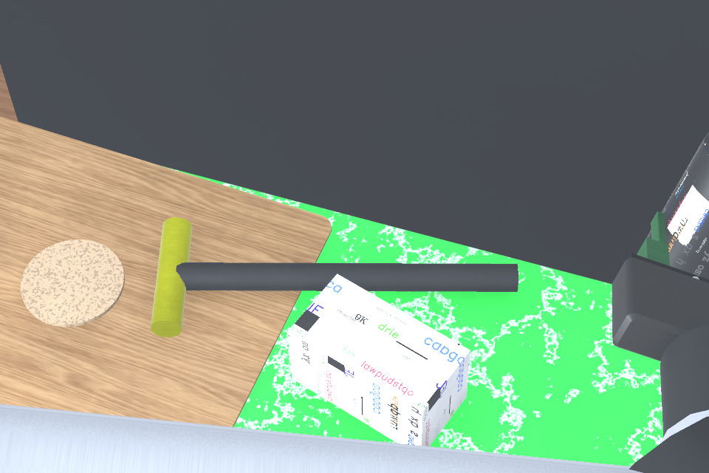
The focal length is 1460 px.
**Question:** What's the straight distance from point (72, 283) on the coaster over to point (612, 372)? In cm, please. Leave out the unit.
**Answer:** 47.8

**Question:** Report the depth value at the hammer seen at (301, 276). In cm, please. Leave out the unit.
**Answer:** 127.1

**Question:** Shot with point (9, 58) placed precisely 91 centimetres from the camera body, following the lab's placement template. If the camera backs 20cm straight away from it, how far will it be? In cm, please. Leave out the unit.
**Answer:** 111

